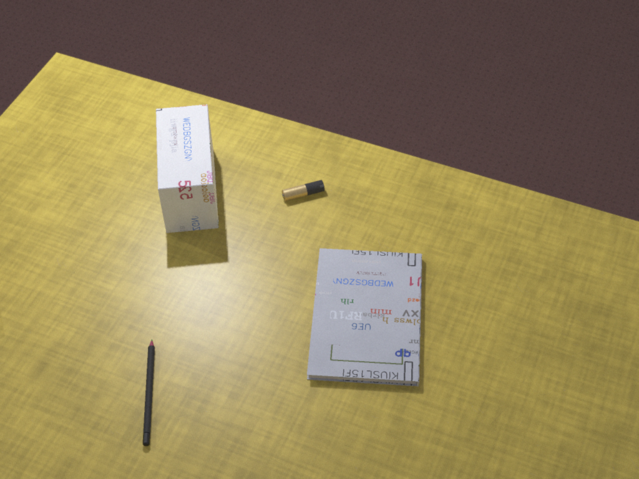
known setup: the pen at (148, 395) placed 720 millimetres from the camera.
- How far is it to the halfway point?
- 360 millimetres
